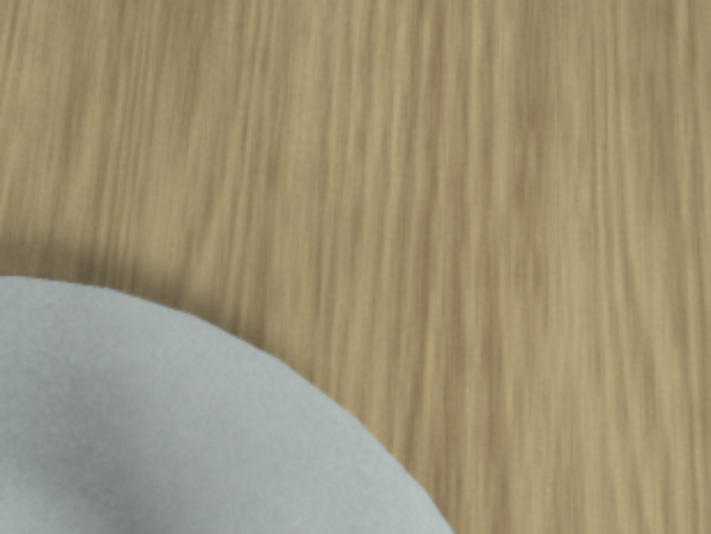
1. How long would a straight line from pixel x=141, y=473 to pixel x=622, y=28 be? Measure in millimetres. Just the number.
139
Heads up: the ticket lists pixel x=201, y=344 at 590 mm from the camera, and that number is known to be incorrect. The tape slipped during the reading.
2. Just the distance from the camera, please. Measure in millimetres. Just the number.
139
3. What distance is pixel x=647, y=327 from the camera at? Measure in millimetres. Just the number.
171
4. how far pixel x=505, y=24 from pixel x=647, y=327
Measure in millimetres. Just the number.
71
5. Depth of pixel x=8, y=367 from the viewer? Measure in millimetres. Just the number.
132
